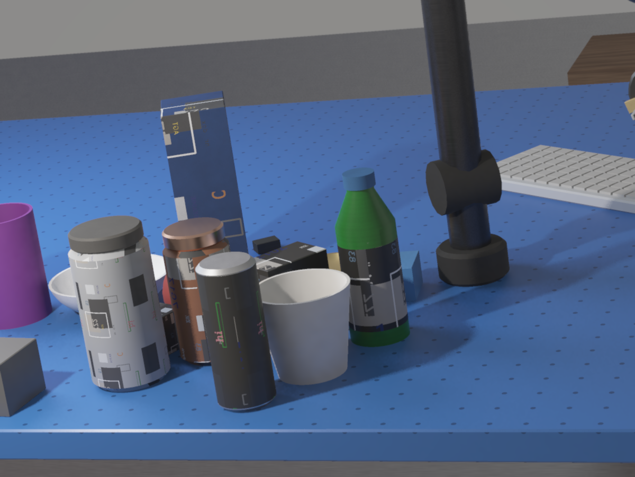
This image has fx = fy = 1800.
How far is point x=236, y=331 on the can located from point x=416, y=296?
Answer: ~0.29 meters
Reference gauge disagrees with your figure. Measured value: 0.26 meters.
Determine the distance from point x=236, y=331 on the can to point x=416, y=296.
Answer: I'll go with the given 0.26 meters.
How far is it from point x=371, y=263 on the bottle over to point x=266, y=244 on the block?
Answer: 0.31 meters
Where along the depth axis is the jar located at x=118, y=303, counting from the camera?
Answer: 1.45 meters from the camera.
